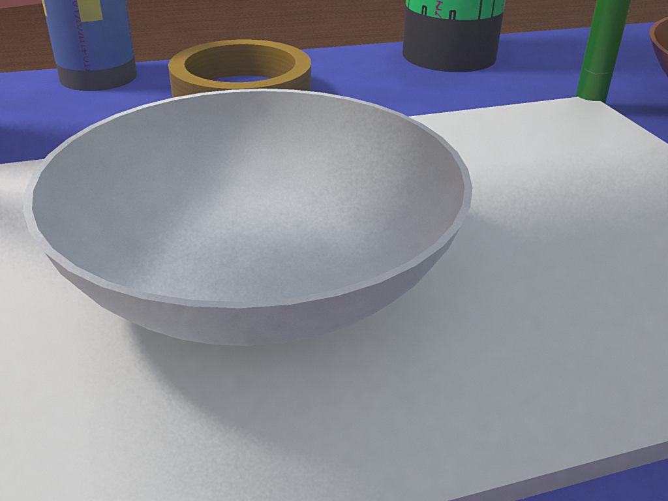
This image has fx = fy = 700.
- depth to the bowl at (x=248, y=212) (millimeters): 334
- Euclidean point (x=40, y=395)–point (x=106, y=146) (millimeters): 119
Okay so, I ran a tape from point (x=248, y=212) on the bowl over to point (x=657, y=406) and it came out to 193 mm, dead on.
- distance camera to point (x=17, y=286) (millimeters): 292
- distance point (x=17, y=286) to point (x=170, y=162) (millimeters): 88
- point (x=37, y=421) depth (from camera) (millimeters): 232
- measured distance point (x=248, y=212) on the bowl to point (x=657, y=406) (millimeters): 193
